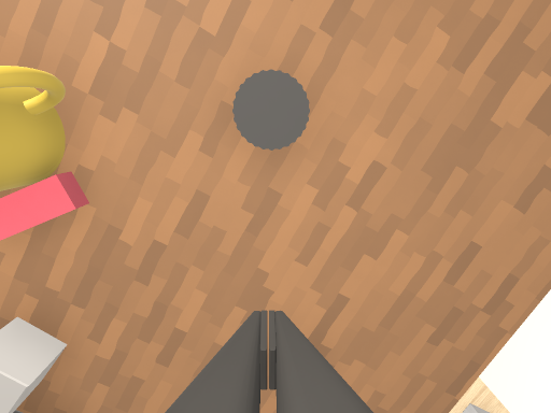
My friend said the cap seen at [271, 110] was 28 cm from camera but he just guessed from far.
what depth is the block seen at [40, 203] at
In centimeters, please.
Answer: 22.5 cm
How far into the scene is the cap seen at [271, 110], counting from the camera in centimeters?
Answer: 21.2 cm
